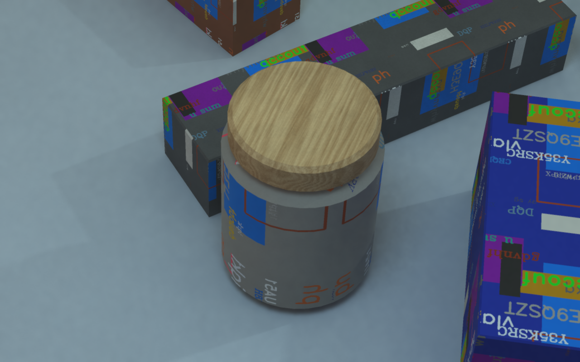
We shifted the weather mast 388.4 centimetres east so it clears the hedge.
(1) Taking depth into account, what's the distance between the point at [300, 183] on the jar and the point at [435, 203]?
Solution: 12.8 centimetres
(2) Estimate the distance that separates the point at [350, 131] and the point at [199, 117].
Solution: 10.3 centimetres
